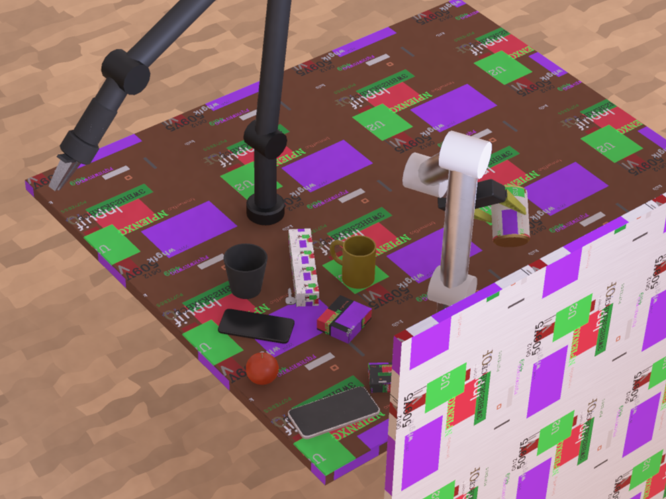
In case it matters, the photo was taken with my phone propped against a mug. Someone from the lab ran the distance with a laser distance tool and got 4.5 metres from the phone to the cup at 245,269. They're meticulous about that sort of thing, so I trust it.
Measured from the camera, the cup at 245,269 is 4.5 metres away.
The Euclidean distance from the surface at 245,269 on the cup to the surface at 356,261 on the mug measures 0.28 metres.
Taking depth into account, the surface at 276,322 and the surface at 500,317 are 0.86 metres apart.
